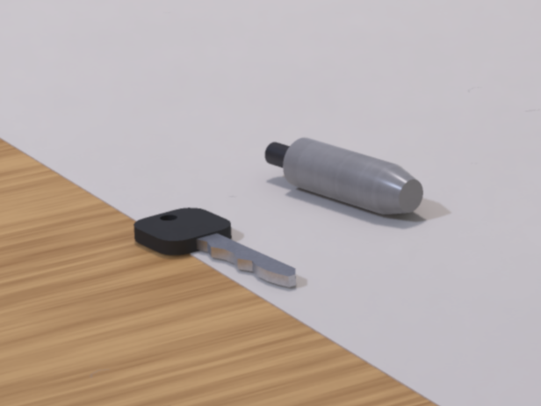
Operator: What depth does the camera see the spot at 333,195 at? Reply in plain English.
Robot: The camera is separated from the spot at 333,195 by 24.1 inches.
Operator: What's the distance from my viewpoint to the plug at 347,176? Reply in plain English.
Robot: The z-distance from the camera to the plug at 347,176 is 23.8 inches.
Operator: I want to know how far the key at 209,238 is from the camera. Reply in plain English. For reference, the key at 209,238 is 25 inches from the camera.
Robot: The distance between the lens and the key at 209,238 is 25 inches.
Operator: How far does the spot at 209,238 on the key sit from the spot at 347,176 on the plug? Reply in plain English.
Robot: The vector from the spot at 347,176 on the plug to the spot at 209,238 on the key has a length of 1.7 inches.
